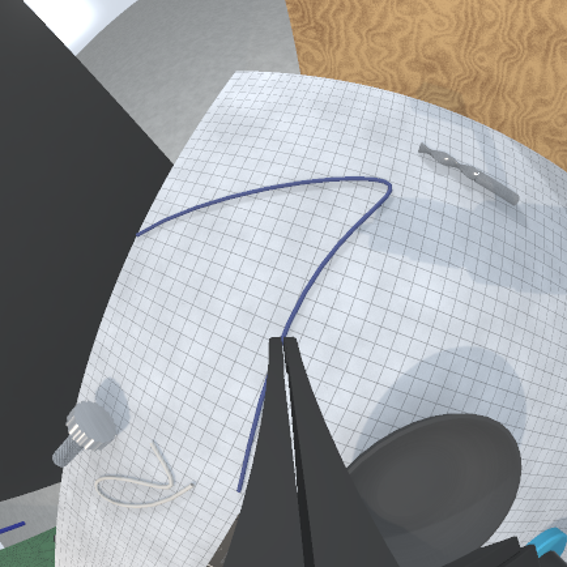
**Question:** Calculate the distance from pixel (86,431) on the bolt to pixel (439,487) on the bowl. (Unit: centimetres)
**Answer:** Roughly 30.2 cm.

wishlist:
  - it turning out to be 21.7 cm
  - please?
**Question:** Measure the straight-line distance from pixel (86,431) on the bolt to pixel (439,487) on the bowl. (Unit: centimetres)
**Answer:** I'd say 30.2 cm.

